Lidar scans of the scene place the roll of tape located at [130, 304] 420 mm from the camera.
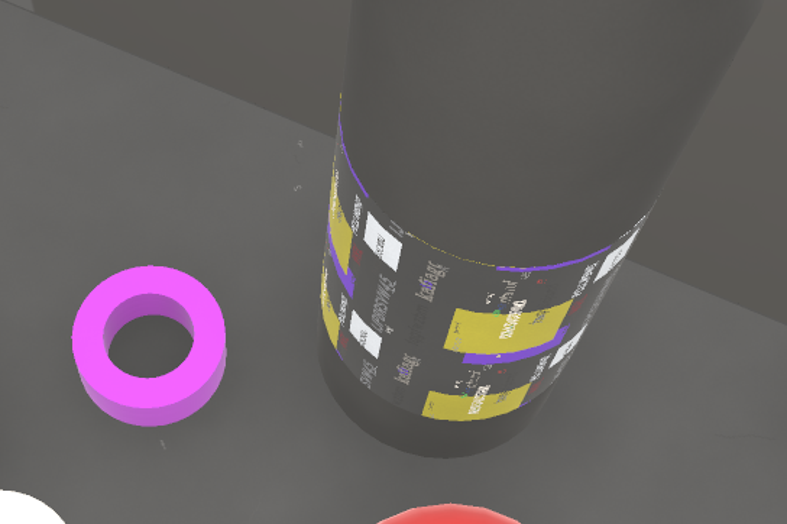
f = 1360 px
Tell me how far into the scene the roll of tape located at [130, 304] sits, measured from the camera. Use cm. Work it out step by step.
Distance from the camera ≈ 42.0 cm (from the question)
So the depth is 42.0 cm.
